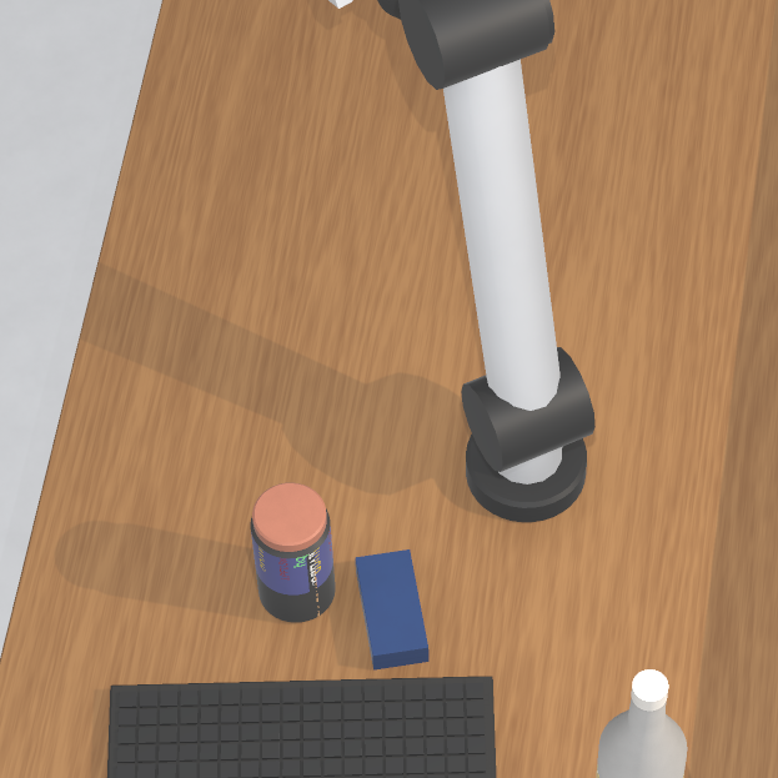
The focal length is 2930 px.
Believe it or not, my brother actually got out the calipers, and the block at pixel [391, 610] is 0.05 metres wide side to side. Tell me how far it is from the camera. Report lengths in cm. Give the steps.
Real size = 5.0 cm (from the question)
Edges: (363, 614), (420, 604)
Size in pixels = √((420 − 363)² + (614 − 604)²) = 58 px
Distance = focal length × real size / size in pixels = 2930 × 5.0 / 58 = 252.6 cm
